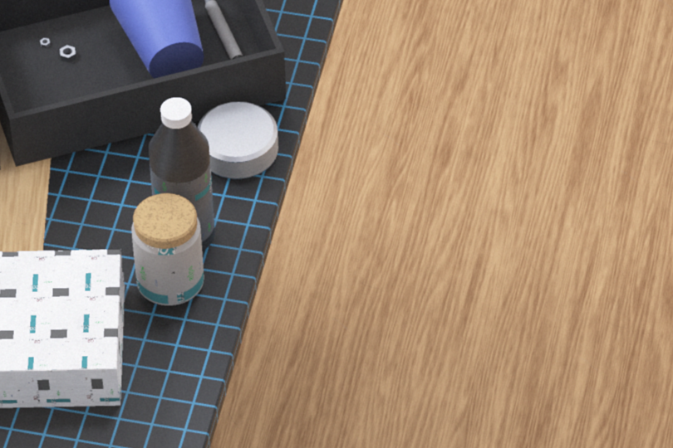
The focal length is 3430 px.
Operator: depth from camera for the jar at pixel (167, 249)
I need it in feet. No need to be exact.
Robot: 11 feet
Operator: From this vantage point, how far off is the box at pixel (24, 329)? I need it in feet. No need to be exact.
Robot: 11 feet
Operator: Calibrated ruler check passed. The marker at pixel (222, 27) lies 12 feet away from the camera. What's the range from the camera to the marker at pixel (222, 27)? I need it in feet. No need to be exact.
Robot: 12 feet
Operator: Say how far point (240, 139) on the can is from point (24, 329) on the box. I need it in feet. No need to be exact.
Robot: 1 foot
